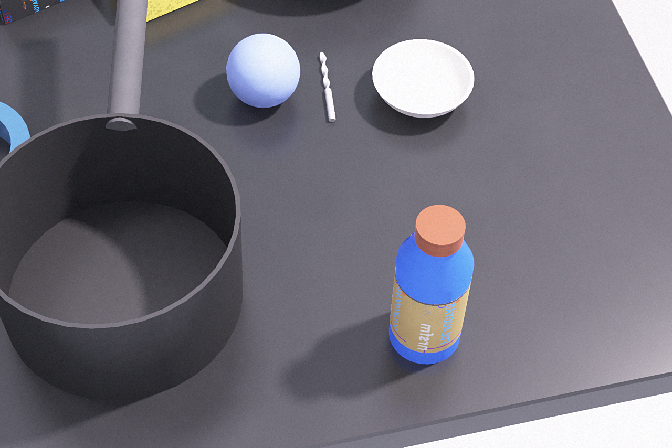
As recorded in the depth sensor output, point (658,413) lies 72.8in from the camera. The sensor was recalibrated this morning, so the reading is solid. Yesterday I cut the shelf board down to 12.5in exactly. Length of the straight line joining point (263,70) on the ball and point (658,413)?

45.3in

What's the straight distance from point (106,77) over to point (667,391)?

19.3in

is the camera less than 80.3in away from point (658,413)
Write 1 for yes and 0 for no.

1

